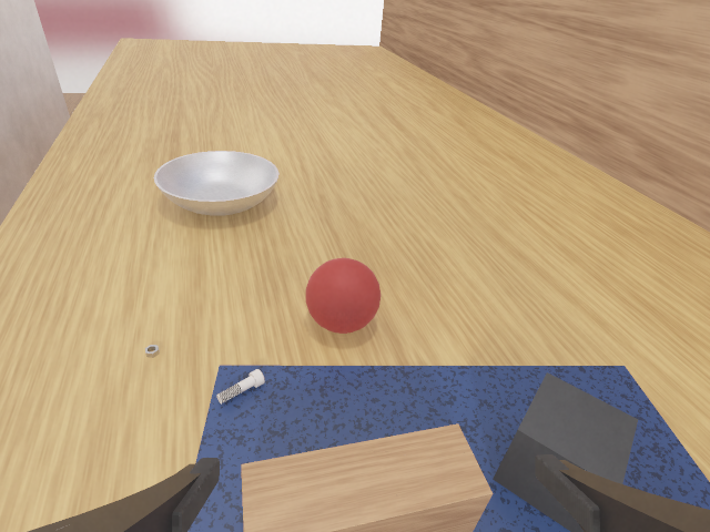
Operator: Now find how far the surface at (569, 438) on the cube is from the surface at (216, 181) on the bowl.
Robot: around 51.8 centimeters
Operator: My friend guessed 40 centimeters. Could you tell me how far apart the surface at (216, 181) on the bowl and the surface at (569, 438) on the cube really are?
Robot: around 51.8 centimeters
